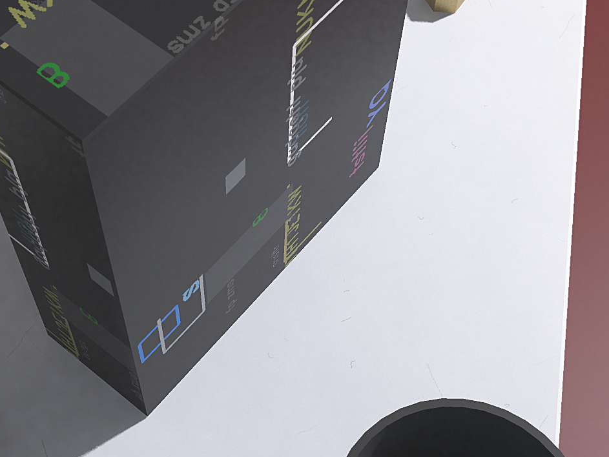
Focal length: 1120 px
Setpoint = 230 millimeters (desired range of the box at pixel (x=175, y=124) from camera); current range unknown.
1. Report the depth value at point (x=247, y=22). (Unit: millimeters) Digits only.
324
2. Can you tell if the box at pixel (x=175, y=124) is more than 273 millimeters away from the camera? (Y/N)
Y
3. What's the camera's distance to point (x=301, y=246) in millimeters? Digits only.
500
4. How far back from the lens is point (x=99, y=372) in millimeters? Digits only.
464
